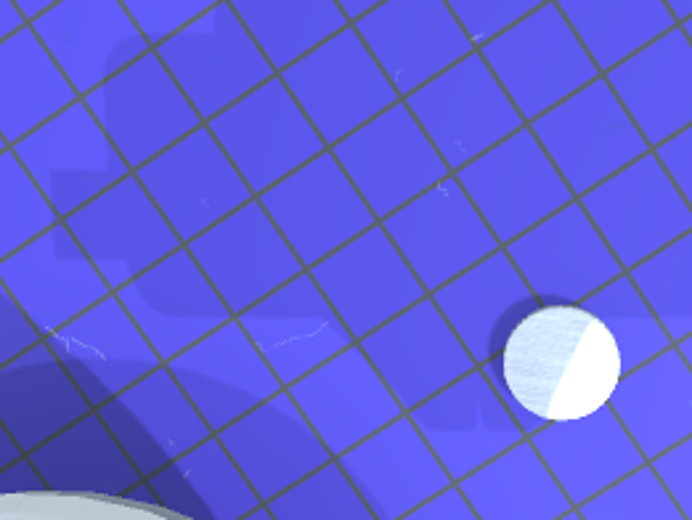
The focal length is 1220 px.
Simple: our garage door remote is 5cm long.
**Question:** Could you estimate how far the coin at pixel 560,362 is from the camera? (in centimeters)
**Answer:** 21.4 cm

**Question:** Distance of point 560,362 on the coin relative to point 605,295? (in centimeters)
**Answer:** 1.4 cm

